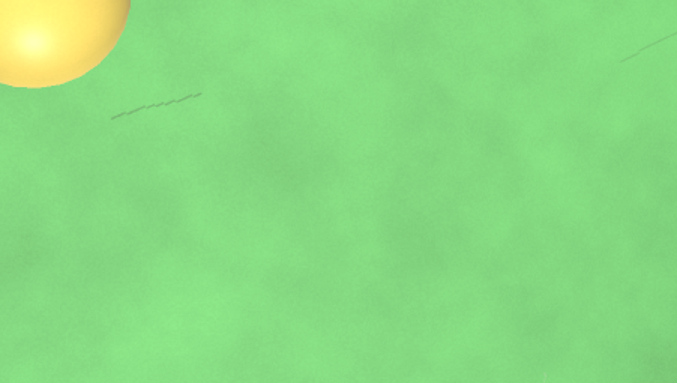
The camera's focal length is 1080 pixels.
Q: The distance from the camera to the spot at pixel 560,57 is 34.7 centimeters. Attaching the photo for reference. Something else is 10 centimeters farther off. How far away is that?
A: 44.7 centimeters
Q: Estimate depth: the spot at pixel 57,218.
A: approximately 32 centimeters
